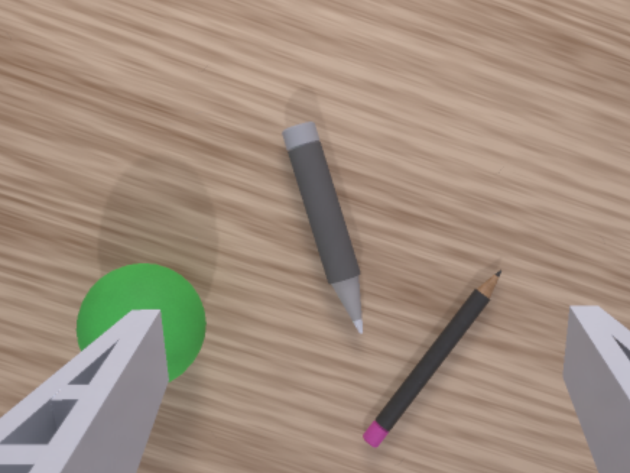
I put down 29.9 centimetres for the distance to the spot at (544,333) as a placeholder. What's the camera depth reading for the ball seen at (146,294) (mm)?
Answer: 339 mm
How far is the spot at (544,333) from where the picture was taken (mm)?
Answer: 389 mm
